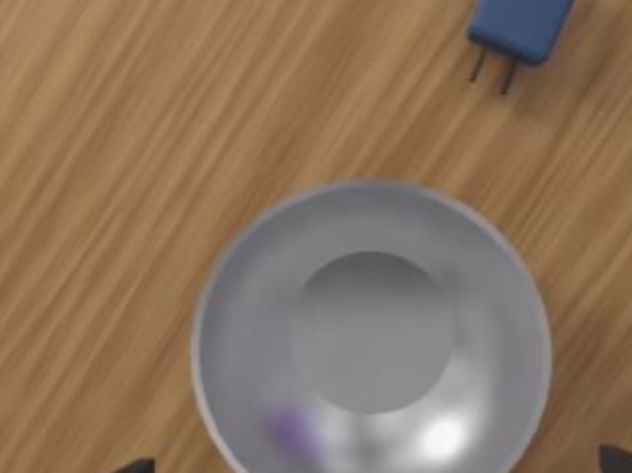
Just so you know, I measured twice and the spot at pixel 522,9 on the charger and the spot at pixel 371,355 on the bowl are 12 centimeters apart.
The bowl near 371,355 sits 19 centimeters from the camera.
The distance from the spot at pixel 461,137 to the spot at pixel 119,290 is 12.8 centimeters.
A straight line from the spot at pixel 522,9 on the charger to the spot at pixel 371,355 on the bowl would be 12 centimeters long.
